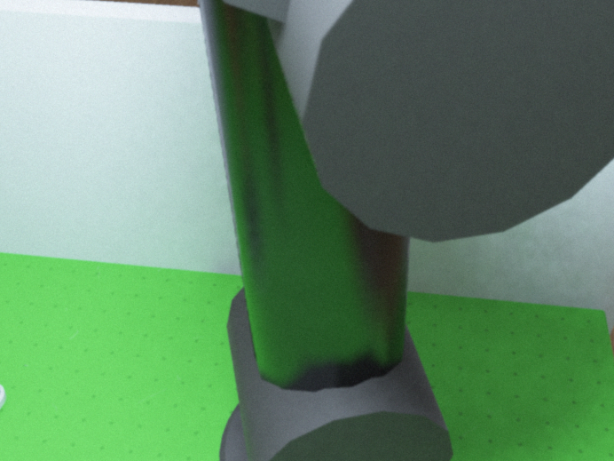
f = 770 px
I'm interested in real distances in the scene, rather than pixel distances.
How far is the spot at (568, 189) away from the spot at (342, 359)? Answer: 14.7 centimetres
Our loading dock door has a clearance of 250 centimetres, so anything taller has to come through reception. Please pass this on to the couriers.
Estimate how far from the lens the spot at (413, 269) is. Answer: 58.3 centimetres
